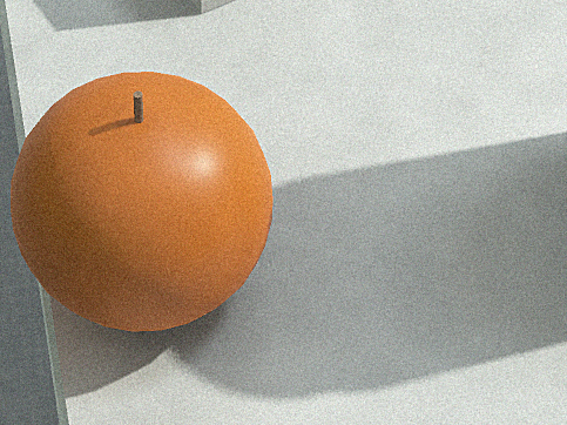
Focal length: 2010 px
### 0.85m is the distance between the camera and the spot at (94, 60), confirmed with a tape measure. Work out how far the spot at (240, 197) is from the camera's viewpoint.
roughly 0.713m

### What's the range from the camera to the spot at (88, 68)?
roughly 0.847m

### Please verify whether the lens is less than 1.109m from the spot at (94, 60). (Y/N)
Y

